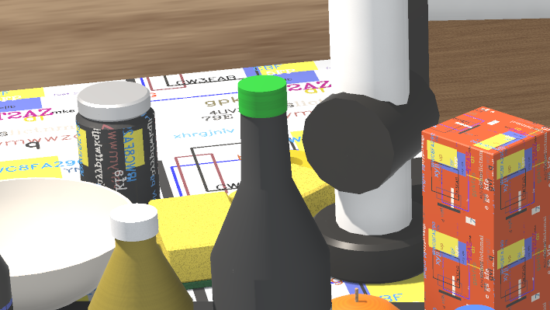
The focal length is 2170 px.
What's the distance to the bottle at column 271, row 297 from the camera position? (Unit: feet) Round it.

4ft

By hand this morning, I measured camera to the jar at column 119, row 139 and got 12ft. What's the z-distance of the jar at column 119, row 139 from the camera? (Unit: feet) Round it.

12ft

